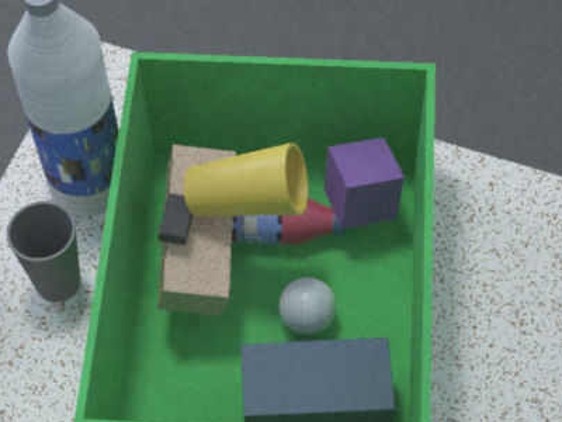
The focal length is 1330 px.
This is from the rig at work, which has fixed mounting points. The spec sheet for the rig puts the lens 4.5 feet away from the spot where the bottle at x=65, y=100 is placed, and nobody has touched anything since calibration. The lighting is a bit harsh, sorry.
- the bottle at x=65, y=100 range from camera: 4.5 feet.
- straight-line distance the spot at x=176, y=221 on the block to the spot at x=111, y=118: 0.5 feet.
